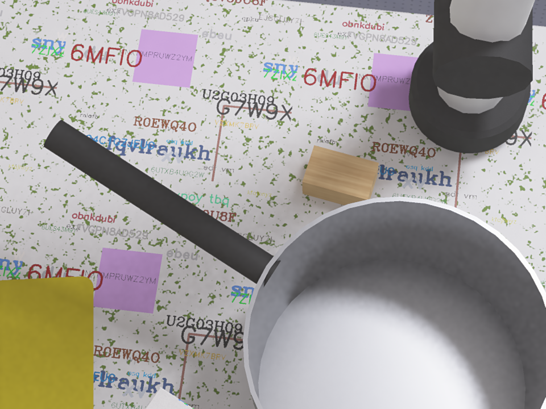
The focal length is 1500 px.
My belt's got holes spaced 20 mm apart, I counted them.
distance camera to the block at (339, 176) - 1095 mm.
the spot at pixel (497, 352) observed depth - 1065 mm.
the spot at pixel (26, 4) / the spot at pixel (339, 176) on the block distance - 290 mm.
